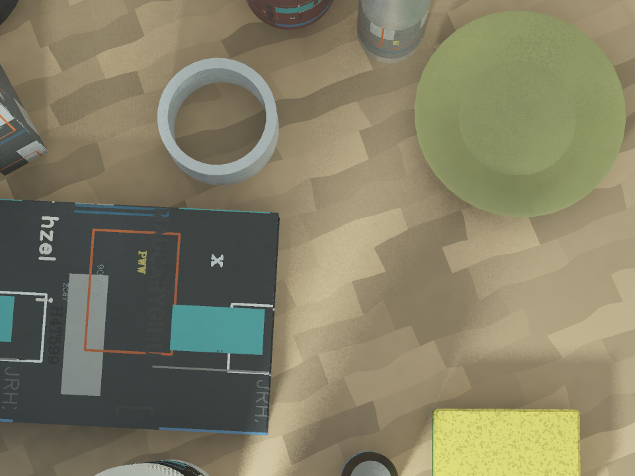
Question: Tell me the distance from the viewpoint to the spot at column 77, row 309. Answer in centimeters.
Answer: 116.5 cm.

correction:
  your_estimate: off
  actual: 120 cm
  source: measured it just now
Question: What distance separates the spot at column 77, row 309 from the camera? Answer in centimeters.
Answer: 120 cm.

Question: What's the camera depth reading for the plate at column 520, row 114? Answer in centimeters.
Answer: 124.7 cm.

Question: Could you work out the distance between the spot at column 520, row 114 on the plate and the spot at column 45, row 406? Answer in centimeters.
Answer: 44.9 cm.

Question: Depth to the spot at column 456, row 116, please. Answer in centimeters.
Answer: 124.7 cm.

